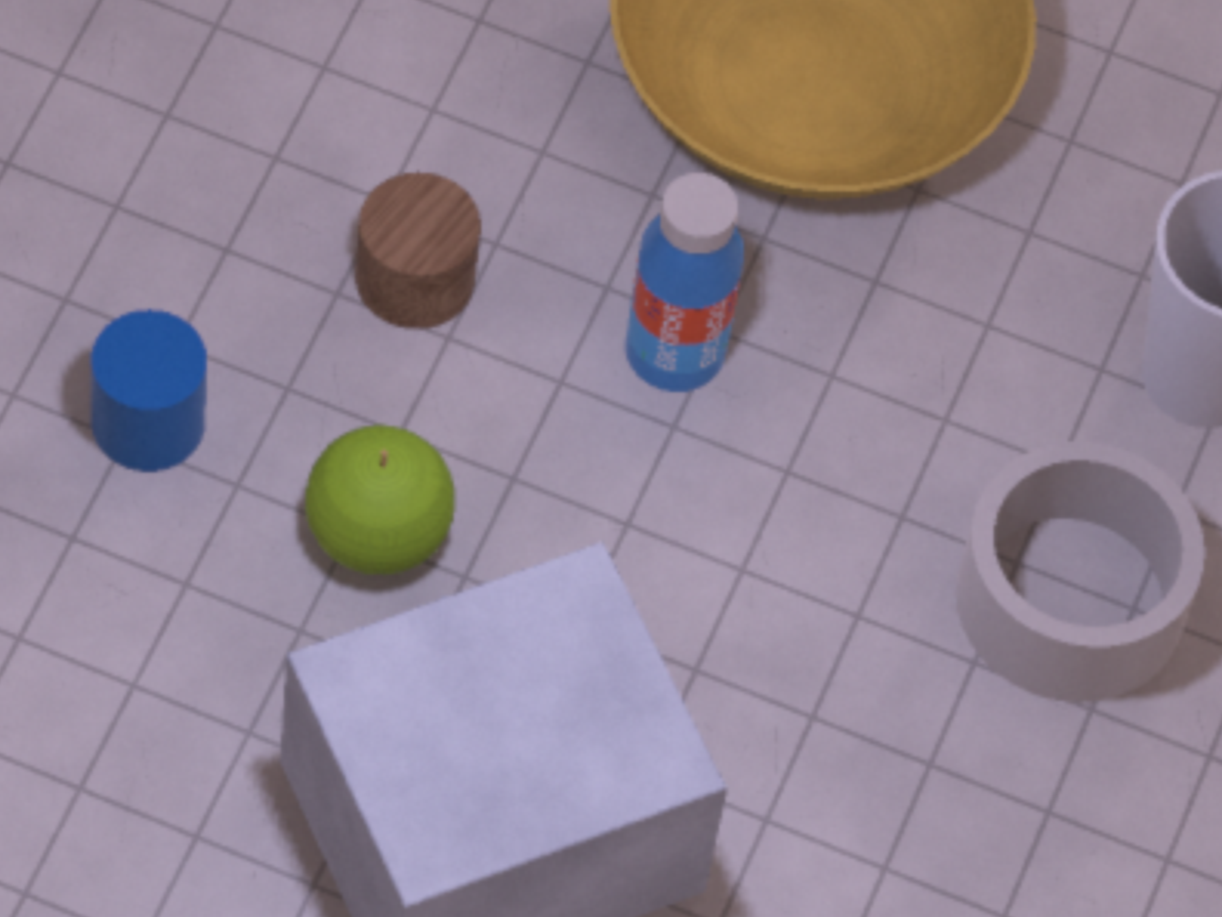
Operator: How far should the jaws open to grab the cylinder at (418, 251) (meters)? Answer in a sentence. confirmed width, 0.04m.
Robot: The physical width of the cylinder at (418, 251) comes out to 0.04m.
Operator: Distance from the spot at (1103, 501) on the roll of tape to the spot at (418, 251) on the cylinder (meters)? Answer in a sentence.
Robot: The straight-line distance between the spot at (418, 251) on the cylinder and the spot at (1103, 501) on the roll of tape is 0.25m.
